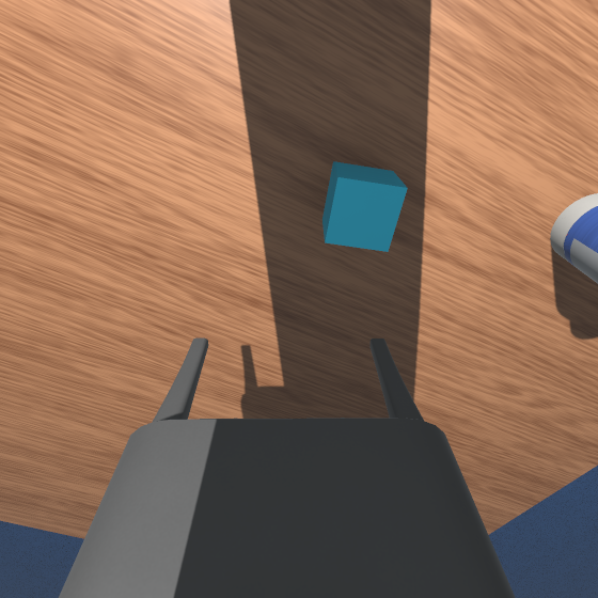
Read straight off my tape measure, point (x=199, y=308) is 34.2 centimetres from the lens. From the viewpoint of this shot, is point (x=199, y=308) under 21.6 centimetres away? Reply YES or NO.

NO

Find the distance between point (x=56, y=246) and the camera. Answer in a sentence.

In camera coordinates, point (x=56, y=246) has a depth of 31 centimetres.

